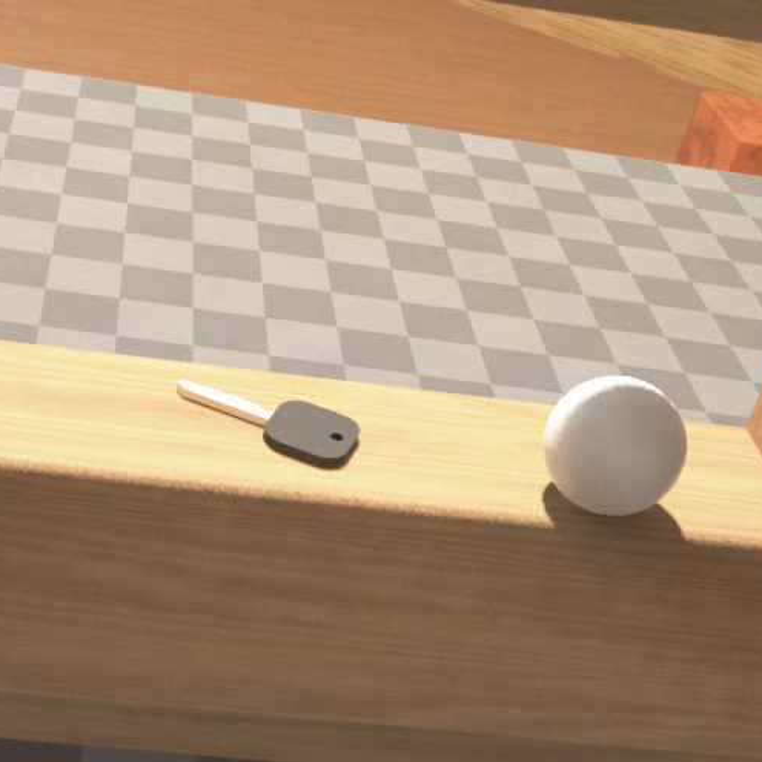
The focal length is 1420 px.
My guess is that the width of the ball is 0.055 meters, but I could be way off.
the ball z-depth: 0.399 meters.
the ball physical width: 0.04 meters.
